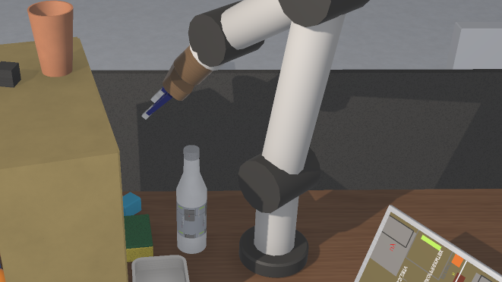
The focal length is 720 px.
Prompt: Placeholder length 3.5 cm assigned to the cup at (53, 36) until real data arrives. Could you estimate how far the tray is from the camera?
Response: approximately 139.3 cm

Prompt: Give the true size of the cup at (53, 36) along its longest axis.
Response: approximately 12.5 cm

